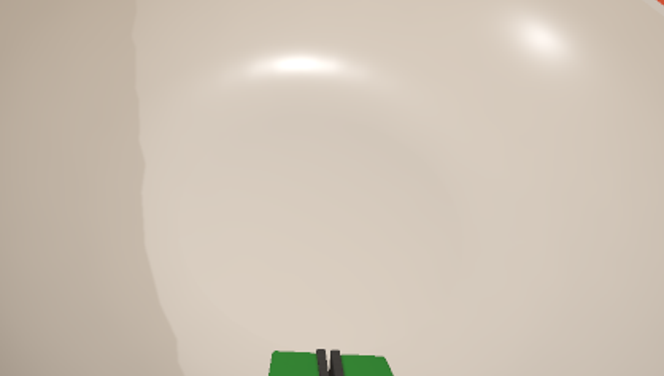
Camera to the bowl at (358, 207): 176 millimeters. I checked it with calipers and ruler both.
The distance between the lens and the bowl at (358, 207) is 176 millimeters.
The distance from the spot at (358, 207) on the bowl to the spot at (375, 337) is 35 millimeters.
